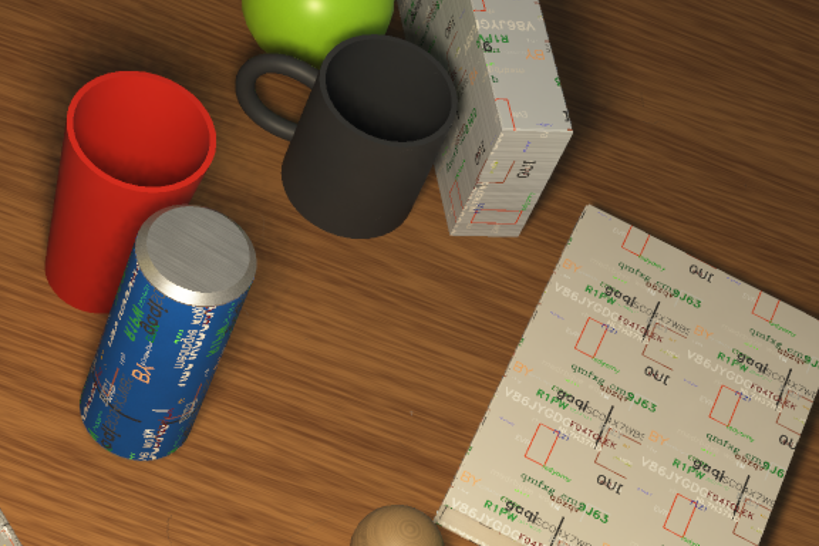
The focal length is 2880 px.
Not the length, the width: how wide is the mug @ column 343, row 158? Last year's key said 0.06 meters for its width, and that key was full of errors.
0.09 meters
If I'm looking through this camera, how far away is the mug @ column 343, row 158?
1.38 meters
